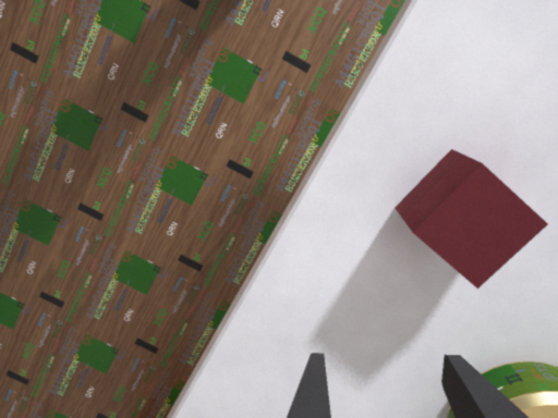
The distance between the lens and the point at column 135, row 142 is 96.3cm.
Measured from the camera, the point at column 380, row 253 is 25.1cm away.
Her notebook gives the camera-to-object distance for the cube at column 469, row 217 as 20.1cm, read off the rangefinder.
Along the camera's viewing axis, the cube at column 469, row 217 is 20.1cm out.
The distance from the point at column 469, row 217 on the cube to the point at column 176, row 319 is 96.2cm.
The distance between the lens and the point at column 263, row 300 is 26.2cm.
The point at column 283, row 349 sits 27cm from the camera.
